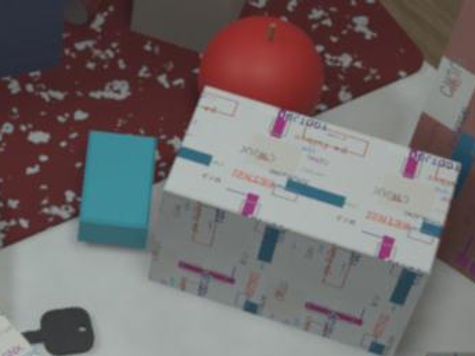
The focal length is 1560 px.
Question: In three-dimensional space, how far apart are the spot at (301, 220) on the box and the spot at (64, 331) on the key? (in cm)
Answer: Approximately 11.9 centimeters.

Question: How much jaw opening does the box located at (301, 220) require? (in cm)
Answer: Approximately 11.5 centimeters.

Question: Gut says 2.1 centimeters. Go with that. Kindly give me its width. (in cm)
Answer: Approximately 11.5 centimeters.

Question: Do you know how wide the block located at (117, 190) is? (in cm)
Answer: Approximately 3.2 centimeters.

